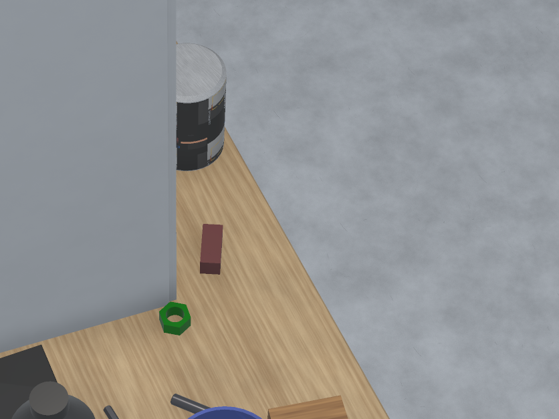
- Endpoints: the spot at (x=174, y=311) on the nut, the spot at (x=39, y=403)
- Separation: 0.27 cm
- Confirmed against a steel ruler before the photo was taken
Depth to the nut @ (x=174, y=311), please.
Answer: ~1.52 metres
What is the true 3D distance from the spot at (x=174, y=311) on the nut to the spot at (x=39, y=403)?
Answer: 0.27 cm can't be right. It looks like about 0.27 metres.
